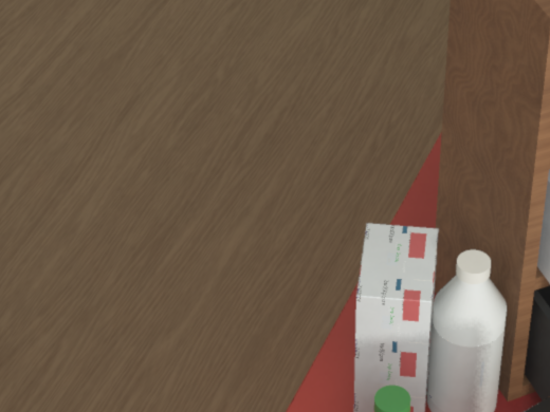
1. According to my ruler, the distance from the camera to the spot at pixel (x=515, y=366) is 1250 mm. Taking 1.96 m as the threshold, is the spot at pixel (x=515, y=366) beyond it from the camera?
no
